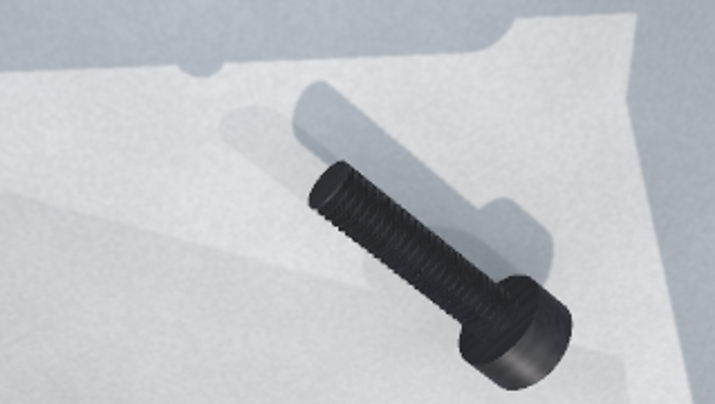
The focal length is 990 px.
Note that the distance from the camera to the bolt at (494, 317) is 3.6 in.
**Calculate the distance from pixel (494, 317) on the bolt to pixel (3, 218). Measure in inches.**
Approx. 1.8 in

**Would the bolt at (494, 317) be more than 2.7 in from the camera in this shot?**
Yes

